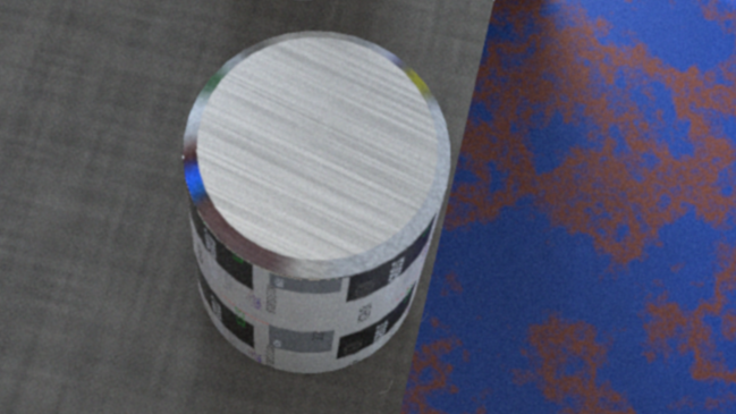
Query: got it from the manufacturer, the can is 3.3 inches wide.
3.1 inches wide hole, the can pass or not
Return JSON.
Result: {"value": false}
